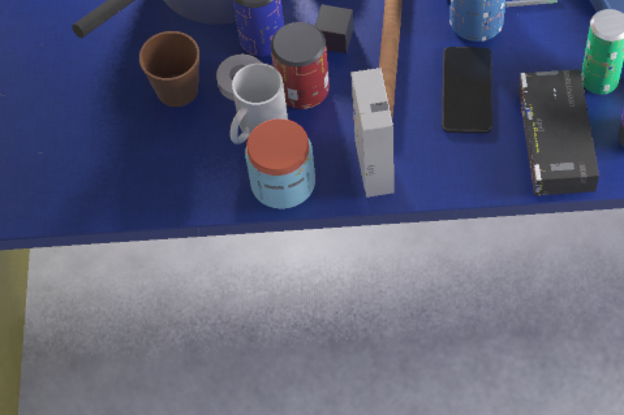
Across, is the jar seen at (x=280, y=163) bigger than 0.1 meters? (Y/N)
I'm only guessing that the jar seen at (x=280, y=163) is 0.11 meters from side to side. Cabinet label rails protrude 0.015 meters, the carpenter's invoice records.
N

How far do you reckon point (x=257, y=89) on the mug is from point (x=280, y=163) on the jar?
0.18 meters

